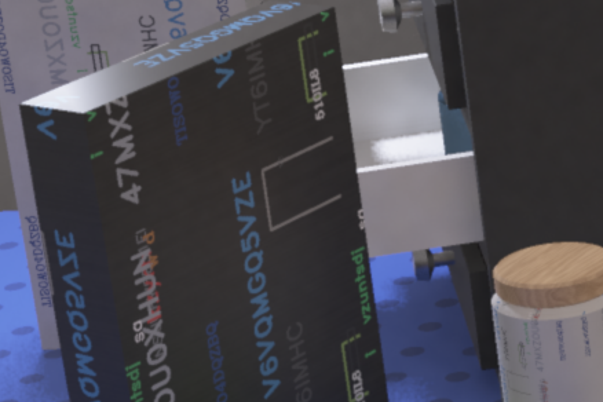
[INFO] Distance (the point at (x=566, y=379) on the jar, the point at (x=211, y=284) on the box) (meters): 0.21
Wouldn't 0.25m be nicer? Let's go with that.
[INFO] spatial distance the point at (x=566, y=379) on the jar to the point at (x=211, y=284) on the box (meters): 0.21
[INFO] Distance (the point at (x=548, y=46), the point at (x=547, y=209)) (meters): 0.11
